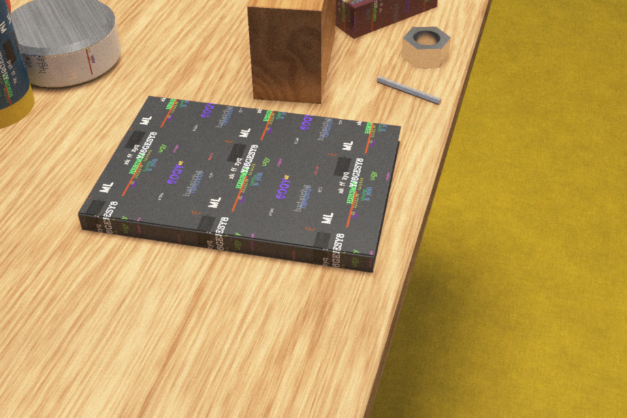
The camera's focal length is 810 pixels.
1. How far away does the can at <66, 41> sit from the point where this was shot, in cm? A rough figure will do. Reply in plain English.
Close to 58 centimeters.
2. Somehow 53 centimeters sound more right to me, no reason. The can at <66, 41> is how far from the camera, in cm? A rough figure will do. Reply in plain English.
That's 58 centimeters.
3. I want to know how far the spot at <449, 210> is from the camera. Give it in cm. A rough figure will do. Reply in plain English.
Its depth is about 169 centimeters.
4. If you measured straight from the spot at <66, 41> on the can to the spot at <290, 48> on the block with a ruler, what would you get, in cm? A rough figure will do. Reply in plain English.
Straight line: 16 centimeters.
